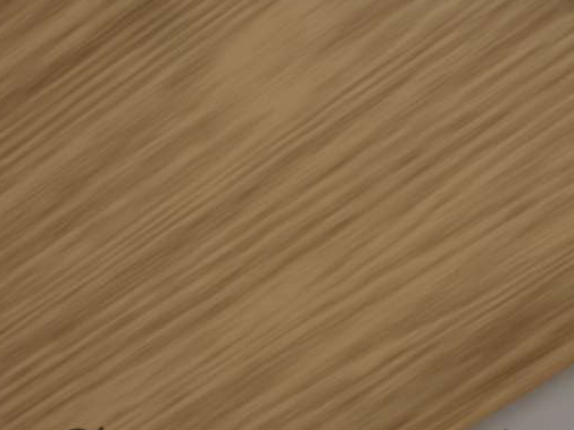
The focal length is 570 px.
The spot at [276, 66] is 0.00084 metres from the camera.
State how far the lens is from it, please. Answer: I think there's been a mix-up: it looks like 0.198 metres, not 0.00084 metres.
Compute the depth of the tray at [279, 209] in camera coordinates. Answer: 0.199 metres
